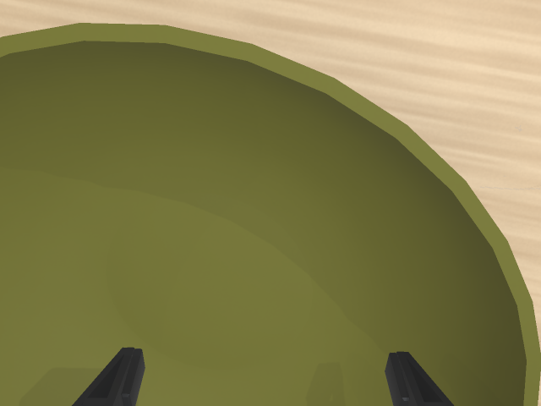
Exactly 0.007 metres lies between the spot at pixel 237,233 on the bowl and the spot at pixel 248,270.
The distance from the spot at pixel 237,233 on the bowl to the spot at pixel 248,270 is 0.007 metres.
